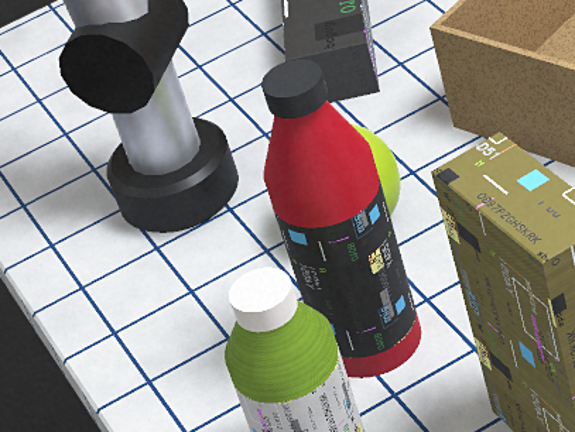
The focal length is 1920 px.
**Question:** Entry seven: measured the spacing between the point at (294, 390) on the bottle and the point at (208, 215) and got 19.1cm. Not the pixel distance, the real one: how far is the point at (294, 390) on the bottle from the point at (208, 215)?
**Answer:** 19.1cm

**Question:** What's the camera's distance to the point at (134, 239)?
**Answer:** 87.6cm

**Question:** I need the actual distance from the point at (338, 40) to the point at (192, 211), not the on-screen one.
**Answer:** 11.2cm

